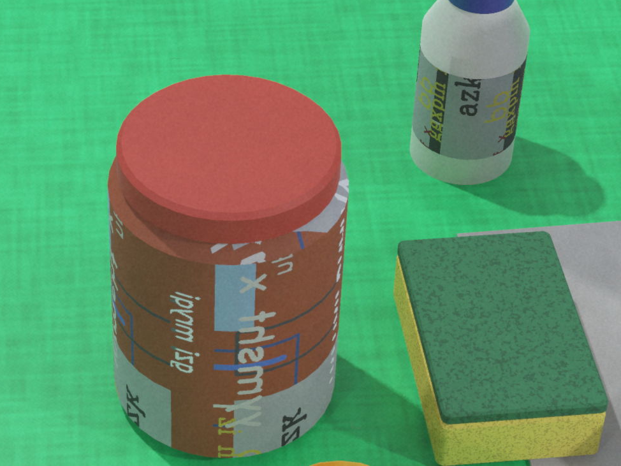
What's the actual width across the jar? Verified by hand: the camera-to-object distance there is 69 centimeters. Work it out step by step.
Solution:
Distance ≈ 69.0 cm (as stated)
Edge pixels: (110, 266), (342, 266)
Size in pixels = 342 - 110 = 232 px
Focal length ≈ 1960 px
Actual size = distance * size in pixels / focal length = 69.0 * 232 / 1960 = 8.2 cm
